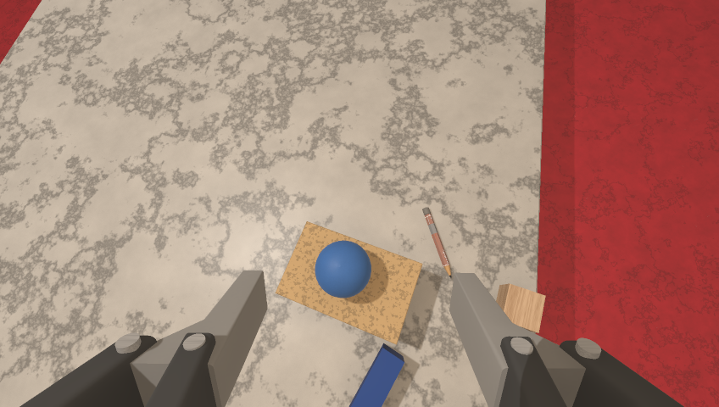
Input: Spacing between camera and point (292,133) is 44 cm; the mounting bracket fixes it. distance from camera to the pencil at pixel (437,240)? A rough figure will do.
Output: 37 cm
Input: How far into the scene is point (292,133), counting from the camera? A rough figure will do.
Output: 44 cm
